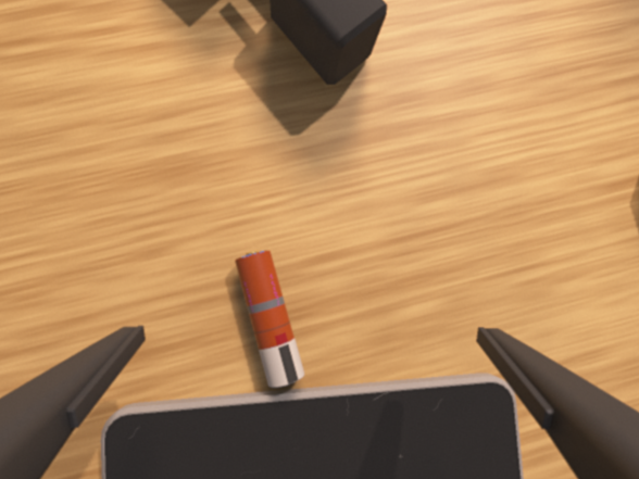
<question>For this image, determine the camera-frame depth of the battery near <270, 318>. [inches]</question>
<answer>5.6</answer>
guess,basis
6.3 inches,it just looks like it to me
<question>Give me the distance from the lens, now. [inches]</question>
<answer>5.6</answer>
